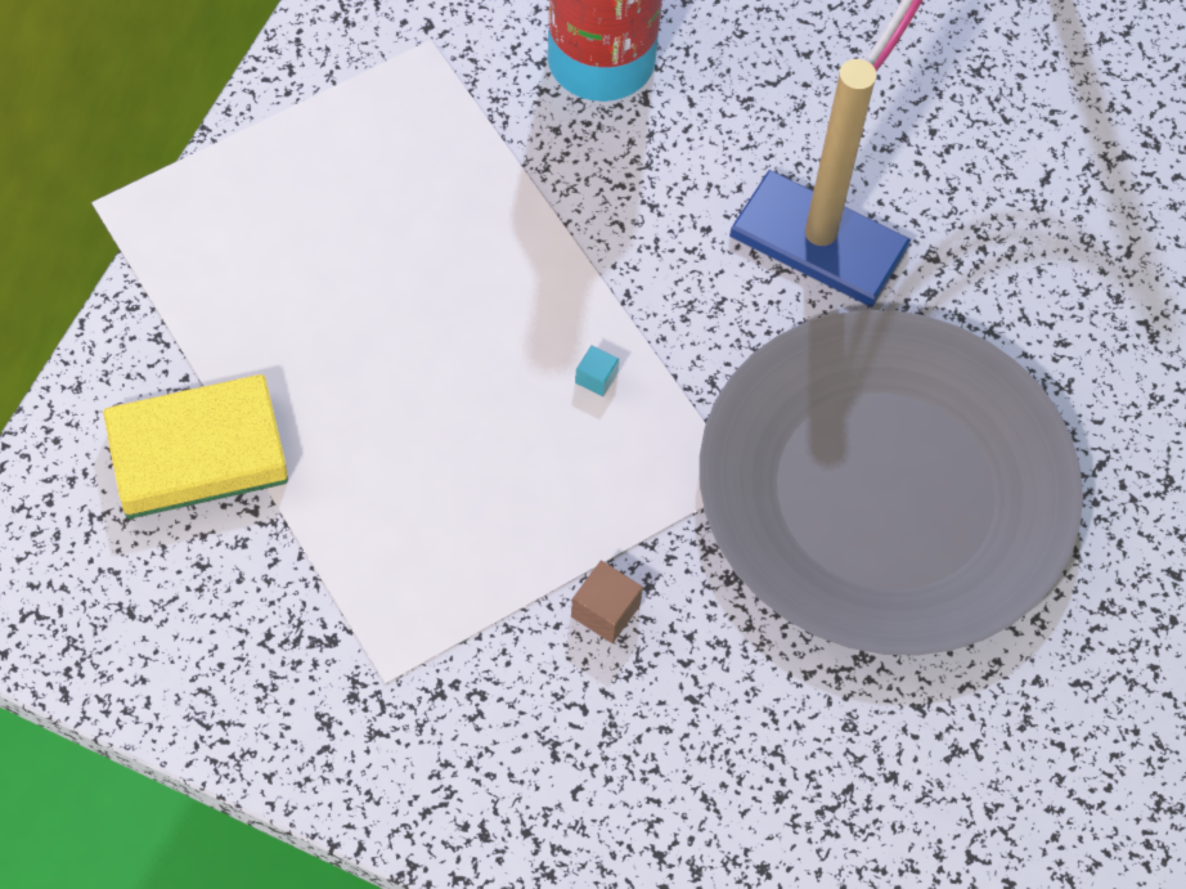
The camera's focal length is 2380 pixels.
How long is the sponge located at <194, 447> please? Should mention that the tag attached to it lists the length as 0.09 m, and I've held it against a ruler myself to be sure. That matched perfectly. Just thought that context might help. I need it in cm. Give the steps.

Physical size ~ 9.0 cm (given)
Answer: 9.0 cm
